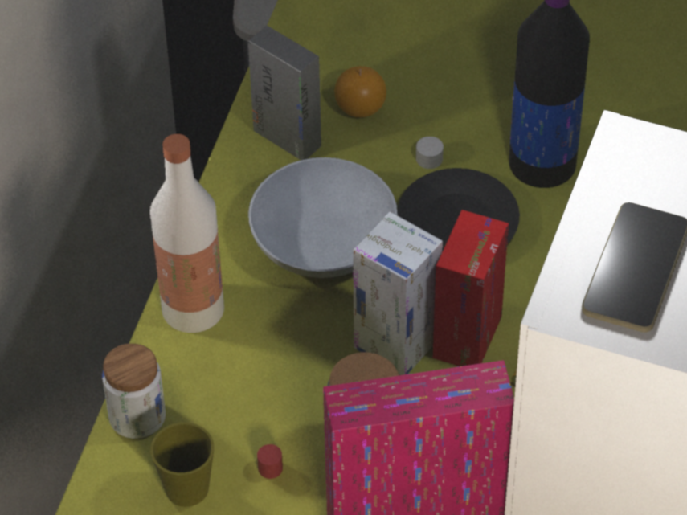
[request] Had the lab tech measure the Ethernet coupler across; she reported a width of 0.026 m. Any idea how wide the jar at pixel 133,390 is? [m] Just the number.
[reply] 0.06
